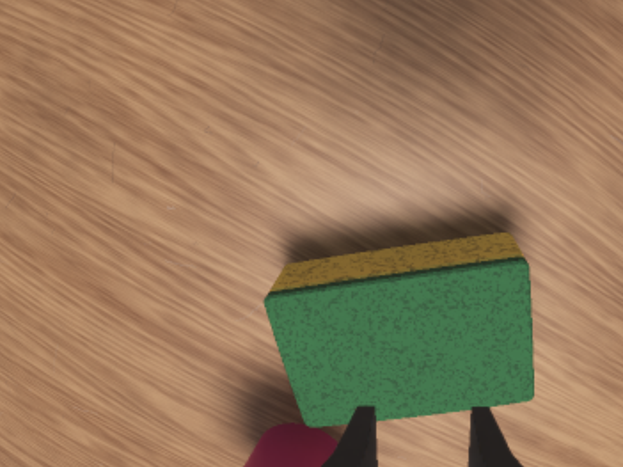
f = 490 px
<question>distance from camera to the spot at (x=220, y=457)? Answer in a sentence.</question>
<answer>Along the camera's viewing axis, the spot at (x=220, y=457) is 281 mm out.</answer>
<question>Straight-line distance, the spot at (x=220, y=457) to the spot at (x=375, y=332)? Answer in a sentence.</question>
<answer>Between the spot at (x=220, y=457) and the spot at (x=375, y=332), the distance is 159 mm.</answer>
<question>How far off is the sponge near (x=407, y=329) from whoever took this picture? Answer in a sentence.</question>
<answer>The range from the camera to the sponge near (x=407, y=329) is 186 mm.</answer>
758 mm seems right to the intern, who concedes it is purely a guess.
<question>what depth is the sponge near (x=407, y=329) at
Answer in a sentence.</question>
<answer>In camera coordinates, the sponge near (x=407, y=329) has a depth of 186 mm.</answer>
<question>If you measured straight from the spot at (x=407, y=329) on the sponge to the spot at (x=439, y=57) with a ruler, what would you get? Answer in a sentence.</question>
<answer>As the crow flies, the spot at (x=407, y=329) on the sponge to the spot at (x=439, y=57) is 111 mm.</answer>
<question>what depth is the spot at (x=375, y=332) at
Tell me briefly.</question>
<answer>The scene depth at the spot at (x=375, y=332) is 190 mm.</answer>
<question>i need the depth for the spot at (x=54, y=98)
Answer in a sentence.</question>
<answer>The distance between the lens and the spot at (x=54, y=98) is 225 mm.</answer>
